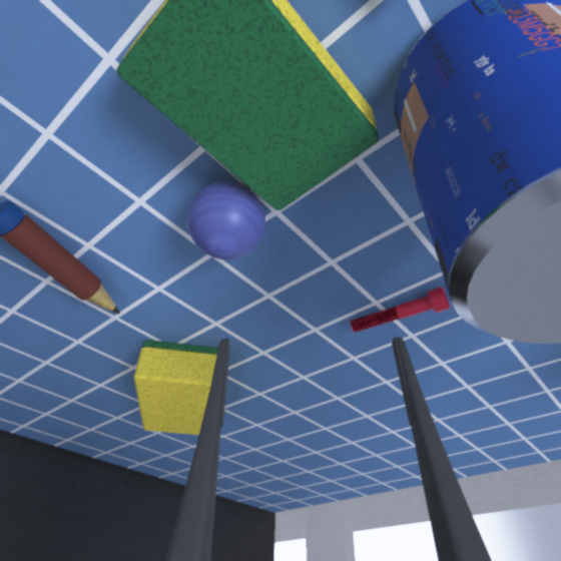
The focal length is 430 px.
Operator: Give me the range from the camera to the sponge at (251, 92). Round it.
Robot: about 16cm
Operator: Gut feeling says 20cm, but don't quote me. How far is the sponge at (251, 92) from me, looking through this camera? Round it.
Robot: about 16cm
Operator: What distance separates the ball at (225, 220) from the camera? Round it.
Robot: about 20cm
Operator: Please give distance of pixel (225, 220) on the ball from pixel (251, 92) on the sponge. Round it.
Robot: about 6cm
